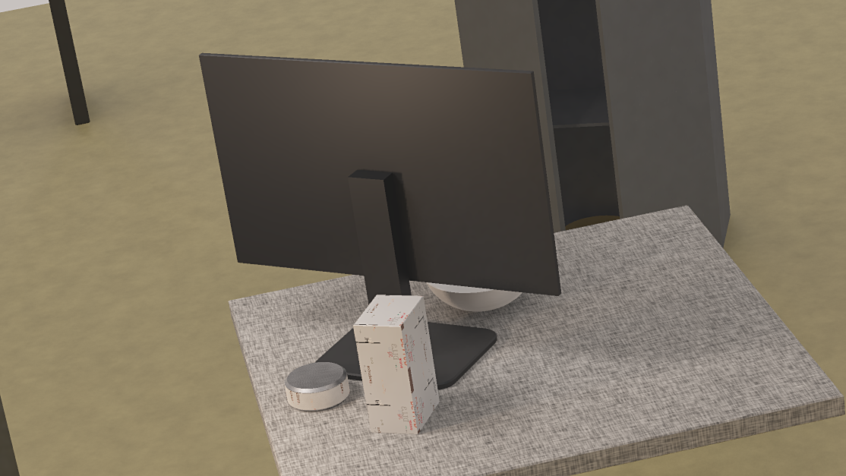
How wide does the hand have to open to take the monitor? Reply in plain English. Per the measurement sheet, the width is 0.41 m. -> The physical width of the monitor comes out to 0.41 m.
